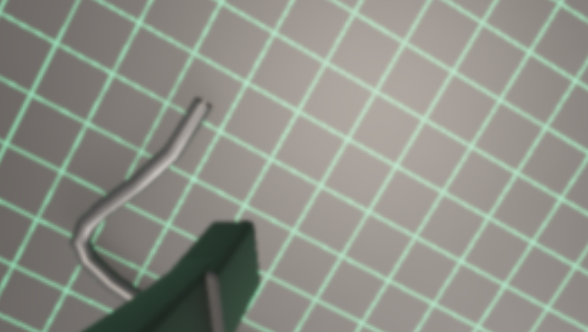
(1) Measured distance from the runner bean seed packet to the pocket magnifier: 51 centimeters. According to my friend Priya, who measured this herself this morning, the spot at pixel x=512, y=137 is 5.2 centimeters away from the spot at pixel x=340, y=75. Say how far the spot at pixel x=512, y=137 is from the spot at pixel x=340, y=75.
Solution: The stated value is 5.2 centimeters.
